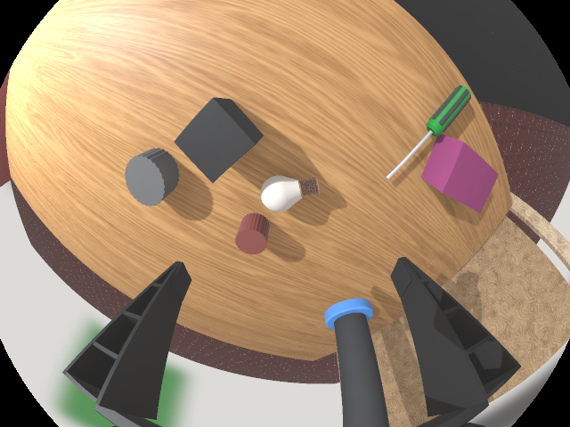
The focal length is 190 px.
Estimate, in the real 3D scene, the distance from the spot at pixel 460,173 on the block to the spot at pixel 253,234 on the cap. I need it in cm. 21.9
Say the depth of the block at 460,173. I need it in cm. 13.3
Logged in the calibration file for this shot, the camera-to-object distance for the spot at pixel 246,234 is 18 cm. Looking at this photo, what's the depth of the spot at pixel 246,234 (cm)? 18
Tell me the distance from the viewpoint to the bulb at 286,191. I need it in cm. 15.8
